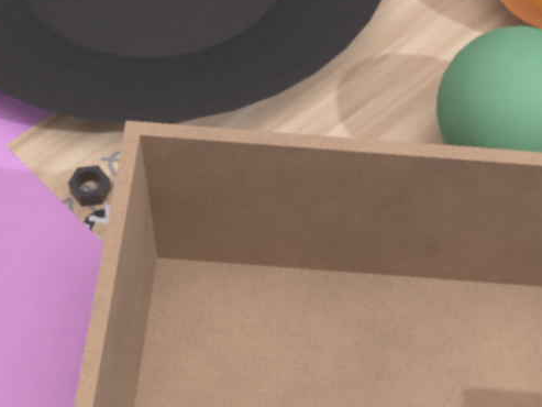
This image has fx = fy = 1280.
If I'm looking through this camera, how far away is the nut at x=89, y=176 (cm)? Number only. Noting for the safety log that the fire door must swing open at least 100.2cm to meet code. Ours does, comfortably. 46.6
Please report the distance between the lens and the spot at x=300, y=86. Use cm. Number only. 49.3
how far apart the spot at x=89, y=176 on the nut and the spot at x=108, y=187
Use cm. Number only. 0.9
